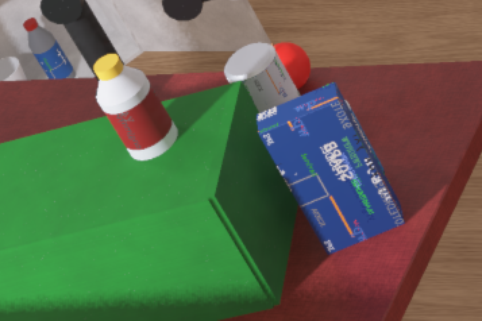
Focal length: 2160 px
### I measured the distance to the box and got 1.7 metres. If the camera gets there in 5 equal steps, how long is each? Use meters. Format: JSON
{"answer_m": 0.34}

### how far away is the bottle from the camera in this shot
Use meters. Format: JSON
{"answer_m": 1.7}

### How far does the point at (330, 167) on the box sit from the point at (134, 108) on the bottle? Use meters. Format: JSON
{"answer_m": 0.16}

